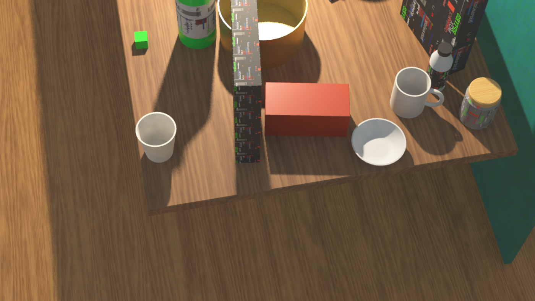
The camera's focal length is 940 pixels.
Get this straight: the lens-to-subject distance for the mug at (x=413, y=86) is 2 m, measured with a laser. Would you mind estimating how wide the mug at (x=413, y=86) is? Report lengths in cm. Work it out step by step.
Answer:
Depth: about 200.0 cm (your figure)
Opposite edges: (389, 101), (430, 82)
Span in the image = sqrt((430 - 389)^2 + (101 - 82)^2) = 45 px
True span = depth * span in the image / focal length = 200.0 * 45 / 940 = 9.6 cm
